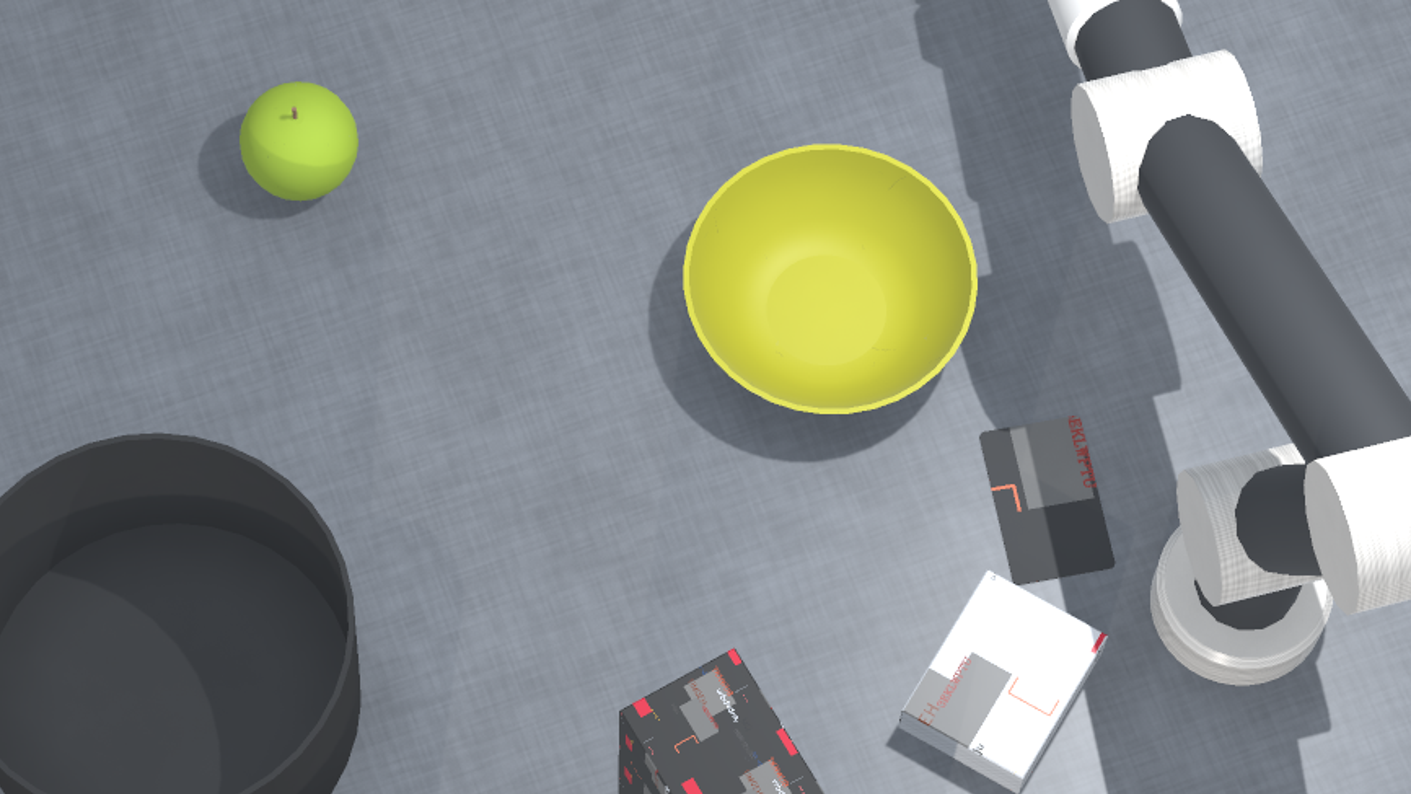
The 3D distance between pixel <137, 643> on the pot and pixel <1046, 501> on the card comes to 0.47 m.
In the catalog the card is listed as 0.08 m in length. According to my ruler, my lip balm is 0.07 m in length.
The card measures 0.05 m across.
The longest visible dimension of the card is 0.08 m.
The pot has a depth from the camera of 2.09 m.
